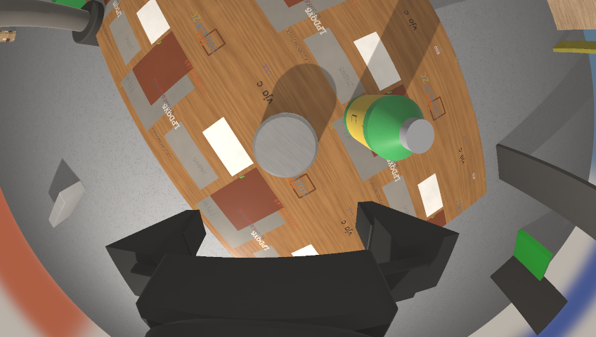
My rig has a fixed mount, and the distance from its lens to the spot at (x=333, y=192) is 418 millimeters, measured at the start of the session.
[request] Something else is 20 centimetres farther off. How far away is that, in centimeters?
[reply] It works out to 61.8 centimetres.
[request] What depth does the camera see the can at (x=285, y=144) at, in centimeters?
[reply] It's 34 centimetres away.
